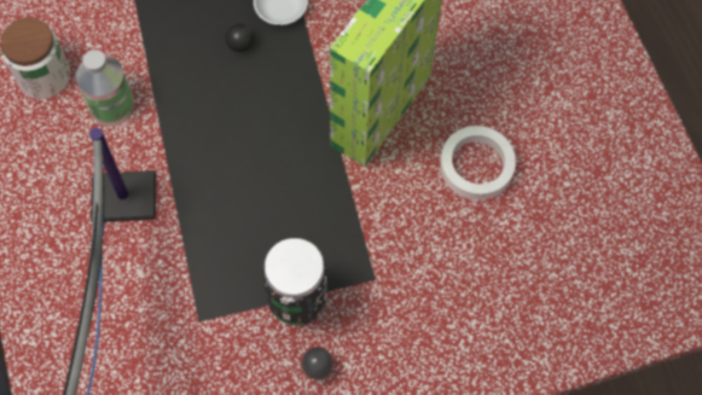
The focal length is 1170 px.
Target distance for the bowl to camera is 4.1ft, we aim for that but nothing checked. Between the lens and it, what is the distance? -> 5.9ft
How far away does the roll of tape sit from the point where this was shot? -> 5.5ft
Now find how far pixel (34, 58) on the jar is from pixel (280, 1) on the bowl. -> 1.3ft
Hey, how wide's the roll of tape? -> 0.3ft
